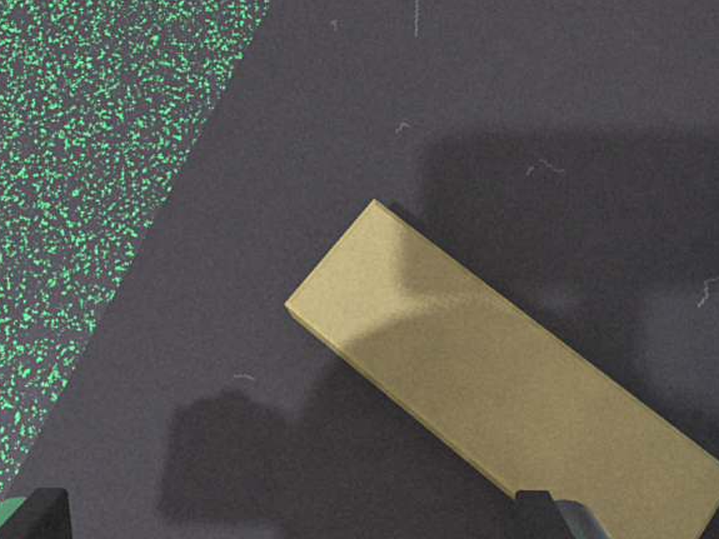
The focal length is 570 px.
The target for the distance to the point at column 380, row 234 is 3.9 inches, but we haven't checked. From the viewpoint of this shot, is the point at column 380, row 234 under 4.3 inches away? No.
